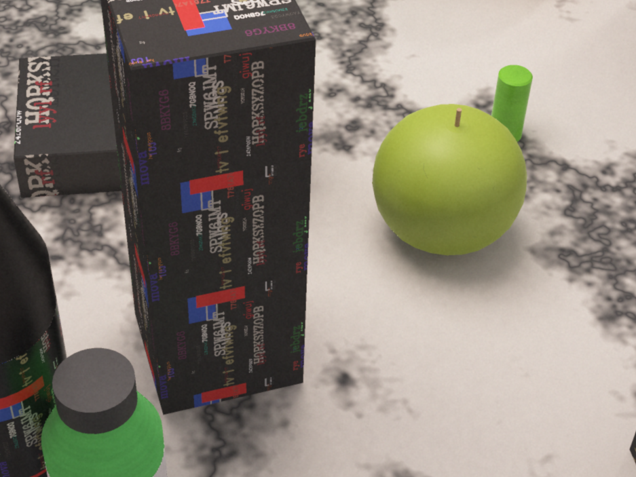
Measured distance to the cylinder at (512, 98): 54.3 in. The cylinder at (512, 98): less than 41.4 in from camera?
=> No
